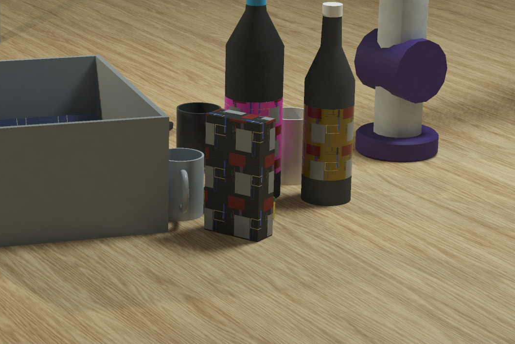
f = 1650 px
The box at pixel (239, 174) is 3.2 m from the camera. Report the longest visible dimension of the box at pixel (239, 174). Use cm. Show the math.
Depth ≈ 320.0 cm (given)
Edges: (237, 237), (240, 112)
Size in the image = √((240 − 237)² + (237 − 112)²) = 125 px
Actual size = depth × size in the image ÷ focal length = 320.0 × 125 ÷ 1650 = 24.2 cm
